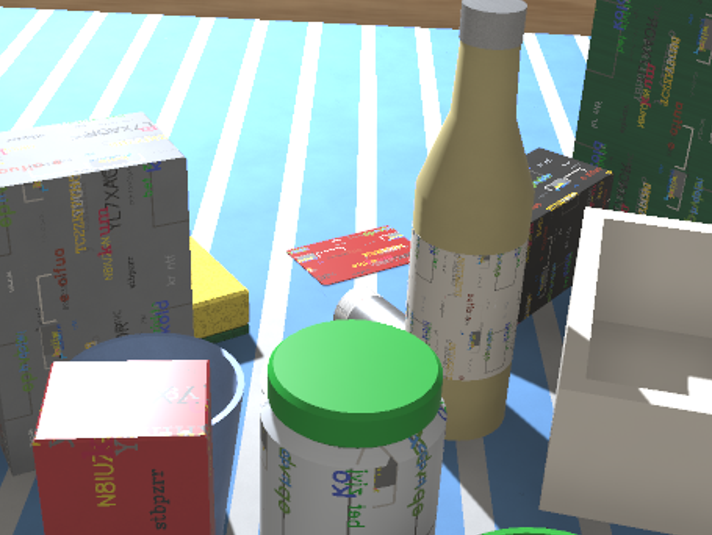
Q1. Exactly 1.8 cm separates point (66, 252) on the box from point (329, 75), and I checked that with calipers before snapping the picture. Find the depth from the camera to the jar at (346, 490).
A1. 38.7 cm from the camera.

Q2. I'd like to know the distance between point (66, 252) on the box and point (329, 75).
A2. About 60.5 cm, going by the photo. Is 1.8 cm a typo?

